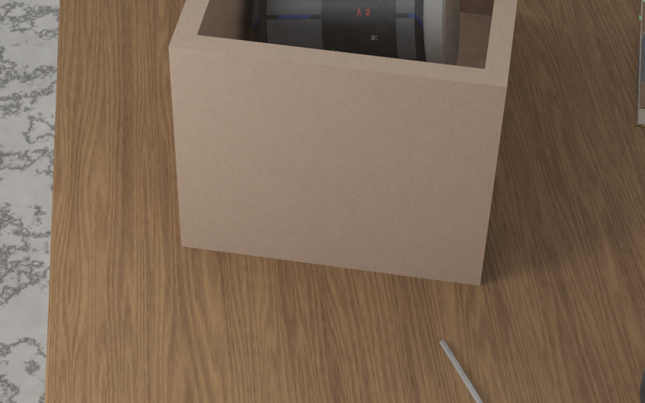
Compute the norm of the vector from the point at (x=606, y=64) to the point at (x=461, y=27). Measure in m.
0.116
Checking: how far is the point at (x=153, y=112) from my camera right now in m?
1.117
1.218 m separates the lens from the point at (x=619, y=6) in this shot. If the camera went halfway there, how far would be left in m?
0.609
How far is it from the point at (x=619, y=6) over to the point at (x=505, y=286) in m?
0.326
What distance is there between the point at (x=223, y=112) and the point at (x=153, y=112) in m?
0.197
